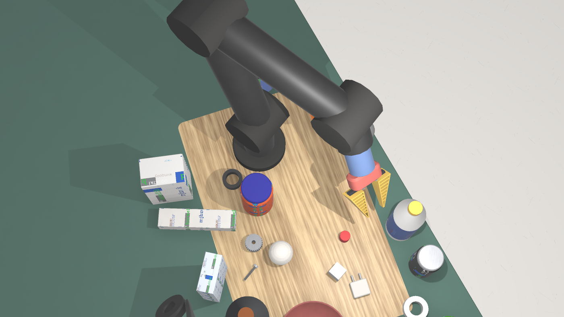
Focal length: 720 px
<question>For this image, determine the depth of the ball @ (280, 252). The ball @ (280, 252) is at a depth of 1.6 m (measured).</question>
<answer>1.6 m.</answer>
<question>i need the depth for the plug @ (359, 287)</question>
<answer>~1.62 m.</answer>
